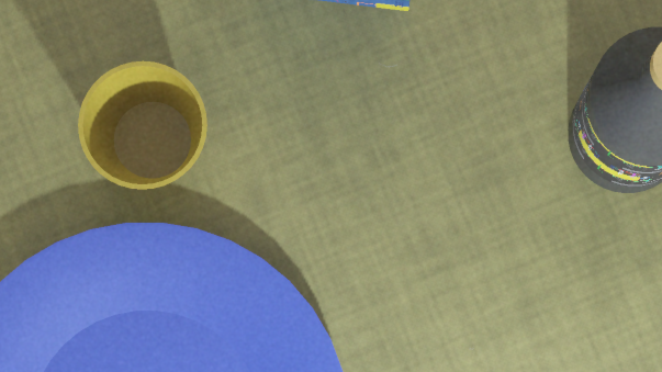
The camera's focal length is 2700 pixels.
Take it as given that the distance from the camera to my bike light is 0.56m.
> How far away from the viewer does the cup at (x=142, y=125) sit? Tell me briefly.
The cup at (x=142, y=125) sits 1.72m from the camera.
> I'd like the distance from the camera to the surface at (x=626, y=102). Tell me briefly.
The depth of the surface at (x=626, y=102) is 1.5m.
